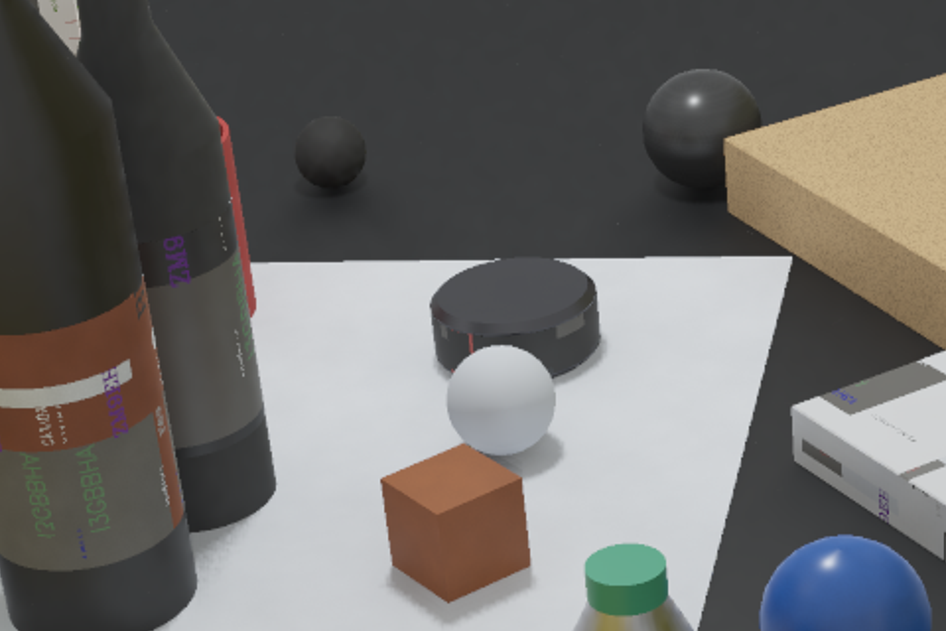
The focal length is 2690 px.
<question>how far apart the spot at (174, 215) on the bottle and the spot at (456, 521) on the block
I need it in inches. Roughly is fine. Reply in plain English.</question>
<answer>They're about 7 inches apart.</answer>
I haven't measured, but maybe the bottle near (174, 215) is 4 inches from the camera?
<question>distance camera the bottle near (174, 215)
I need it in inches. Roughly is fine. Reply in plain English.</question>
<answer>It's about 47 inches away.</answer>
